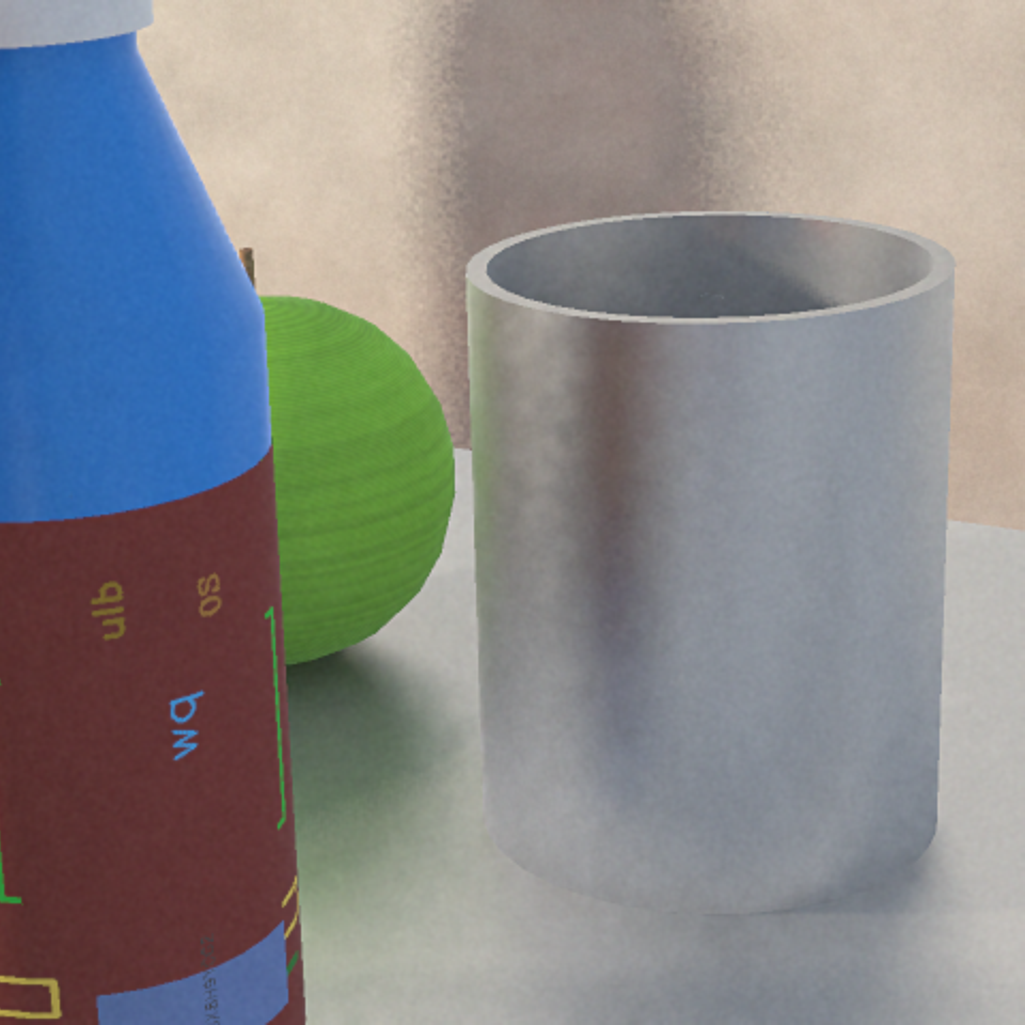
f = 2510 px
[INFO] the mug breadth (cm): 6.9
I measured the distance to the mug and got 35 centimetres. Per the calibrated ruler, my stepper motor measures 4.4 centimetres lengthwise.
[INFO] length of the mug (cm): 11.3
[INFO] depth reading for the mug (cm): 35
